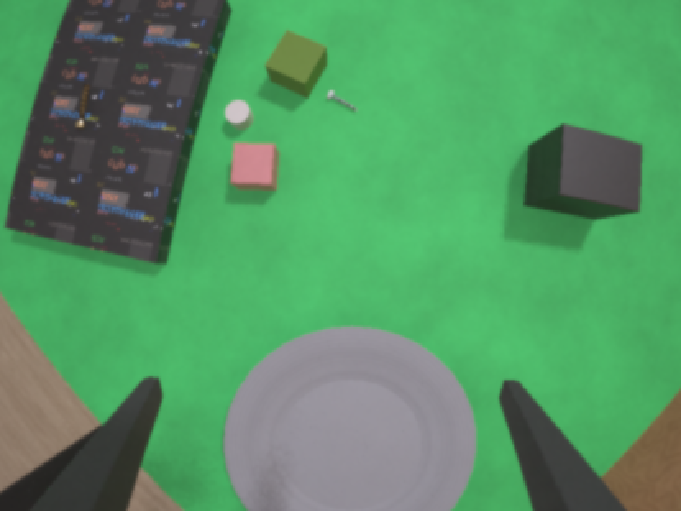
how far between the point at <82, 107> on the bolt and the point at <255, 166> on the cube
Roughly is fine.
~6 in

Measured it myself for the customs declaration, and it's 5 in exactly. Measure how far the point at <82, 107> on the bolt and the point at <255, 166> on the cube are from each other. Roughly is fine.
5 in

